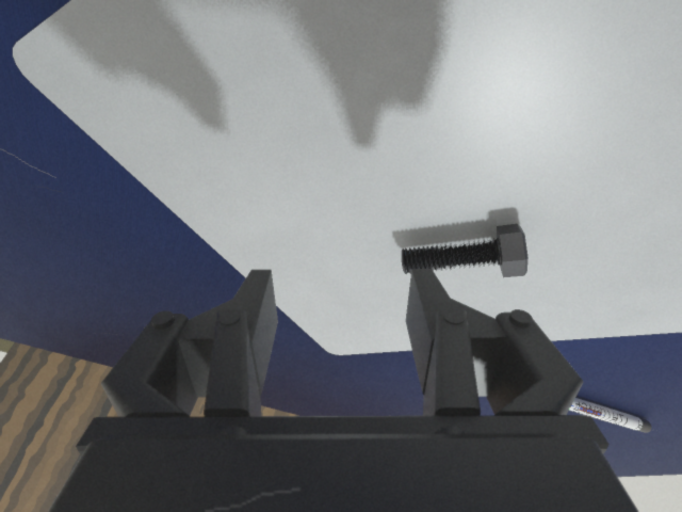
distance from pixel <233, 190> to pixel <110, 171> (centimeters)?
About 5.4 cm, straight-line.
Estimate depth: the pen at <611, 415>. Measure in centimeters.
About 29.5 cm from the camera.
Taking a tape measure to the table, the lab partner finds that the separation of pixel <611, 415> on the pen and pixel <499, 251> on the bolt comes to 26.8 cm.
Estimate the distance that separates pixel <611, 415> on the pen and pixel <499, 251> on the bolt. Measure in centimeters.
Straight line: 26.8 cm.
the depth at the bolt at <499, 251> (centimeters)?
15.2 cm.
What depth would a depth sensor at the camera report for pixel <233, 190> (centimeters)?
Depth: 16.1 cm.
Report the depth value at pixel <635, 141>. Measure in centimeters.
It's 12 cm away.
